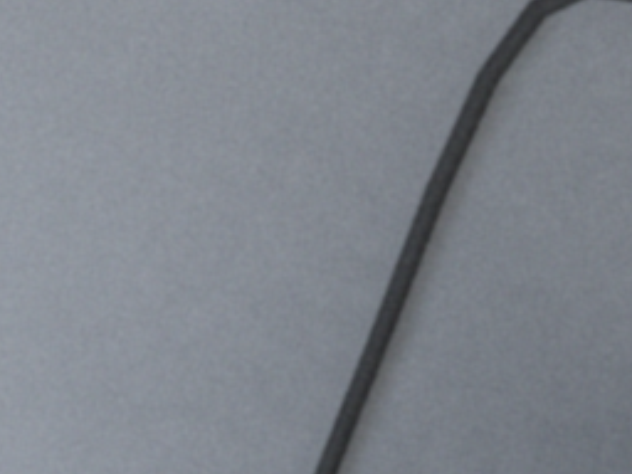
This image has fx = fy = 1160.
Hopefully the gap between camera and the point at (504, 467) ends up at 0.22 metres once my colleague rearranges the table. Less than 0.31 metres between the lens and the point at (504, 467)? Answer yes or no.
yes

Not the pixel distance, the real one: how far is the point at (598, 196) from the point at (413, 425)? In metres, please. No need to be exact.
Straight line: 0.05 metres.

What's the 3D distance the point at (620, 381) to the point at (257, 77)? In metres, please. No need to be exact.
Looks like 0.08 metres.

